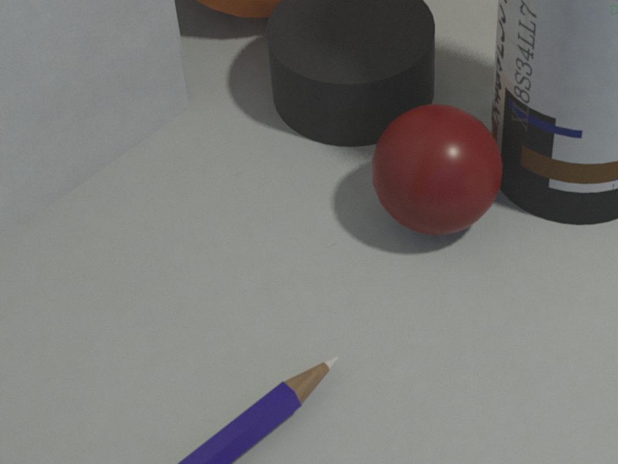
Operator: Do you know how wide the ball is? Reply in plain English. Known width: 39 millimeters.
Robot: According to the information above, 39 millimeters.
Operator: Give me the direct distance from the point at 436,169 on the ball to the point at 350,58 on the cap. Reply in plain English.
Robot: It comes to 63 millimeters.
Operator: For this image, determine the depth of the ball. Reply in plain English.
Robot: That's 387 millimeters.
